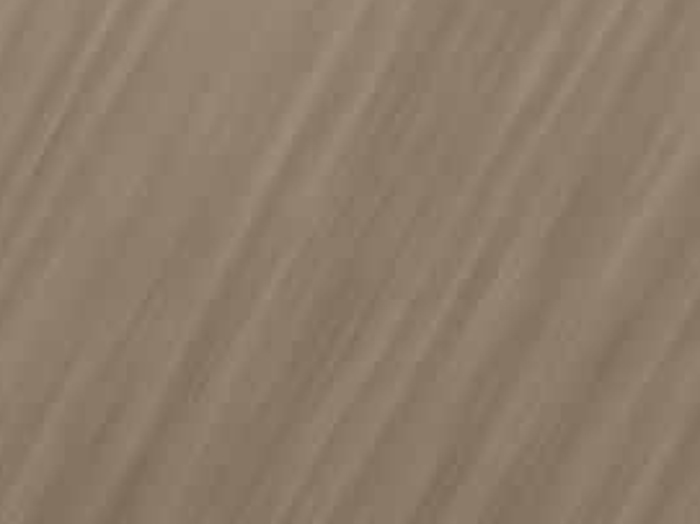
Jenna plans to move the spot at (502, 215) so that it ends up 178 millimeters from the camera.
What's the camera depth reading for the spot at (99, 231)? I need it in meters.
Maybe 0.254 m.
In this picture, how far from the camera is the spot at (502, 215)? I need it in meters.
Roughly 0.26 m.
